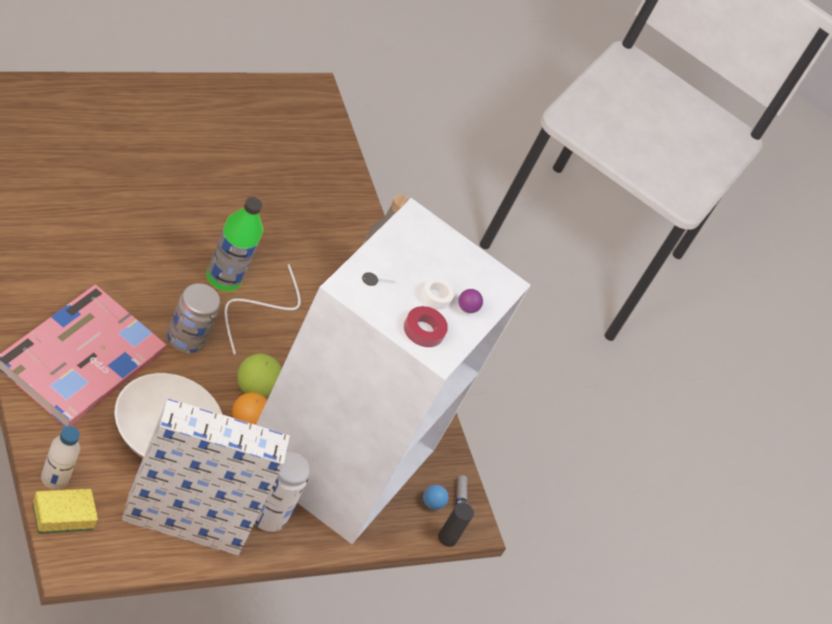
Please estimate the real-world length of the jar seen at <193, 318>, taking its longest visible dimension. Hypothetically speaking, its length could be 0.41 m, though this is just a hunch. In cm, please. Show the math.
Depth ~ 361.9 cm
Edge pixels: (181, 350), (207, 285)
Apparent size = sqrt((207 - 181)**2 + (350 - 285)**2) = 70 px
Focal length ~ 2090 px
Real size = depth * apparent size / focal length = 361.9 * 70 / 2090 = 12.1 cm
